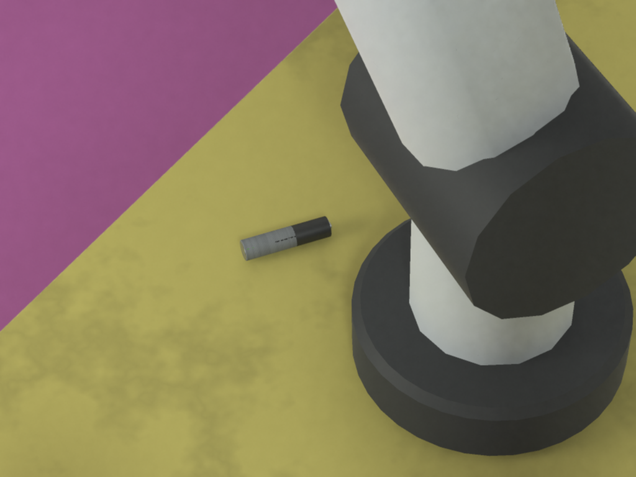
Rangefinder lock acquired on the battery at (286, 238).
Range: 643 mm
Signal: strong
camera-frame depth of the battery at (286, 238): 643 mm
